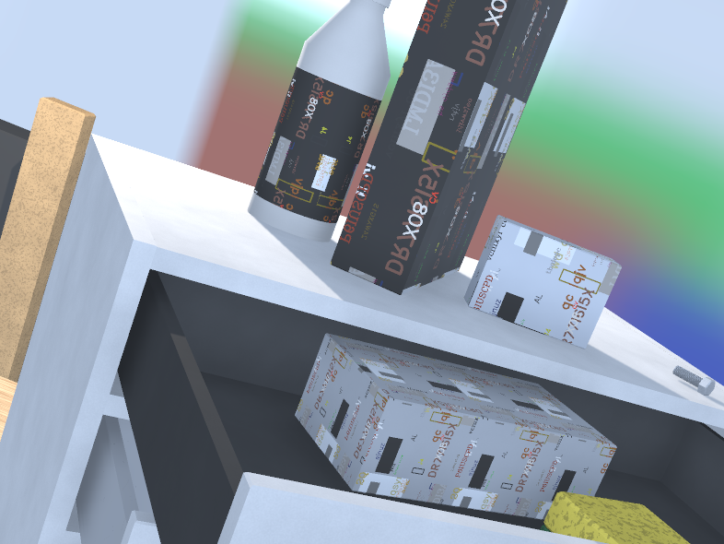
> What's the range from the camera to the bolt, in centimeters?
About 78.8 cm
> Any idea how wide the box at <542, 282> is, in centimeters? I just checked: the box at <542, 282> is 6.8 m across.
Roughly 6.8 cm. The 6.8 m figure must have the wrong number or unit.
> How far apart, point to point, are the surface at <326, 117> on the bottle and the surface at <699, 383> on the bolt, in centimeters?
About 33.4 cm
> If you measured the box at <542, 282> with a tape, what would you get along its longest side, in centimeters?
About 9.7 cm
